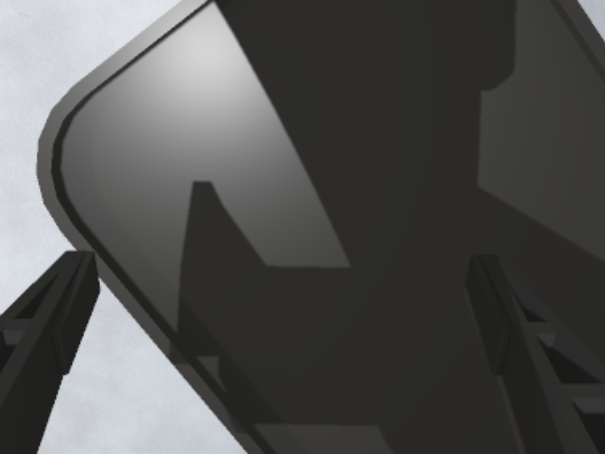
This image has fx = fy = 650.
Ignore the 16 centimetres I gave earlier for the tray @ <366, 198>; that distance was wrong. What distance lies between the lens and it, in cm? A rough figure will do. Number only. 25
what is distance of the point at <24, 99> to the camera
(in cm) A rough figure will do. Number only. 25
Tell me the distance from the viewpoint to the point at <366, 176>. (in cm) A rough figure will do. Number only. 25
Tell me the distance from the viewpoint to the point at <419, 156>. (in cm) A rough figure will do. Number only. 25
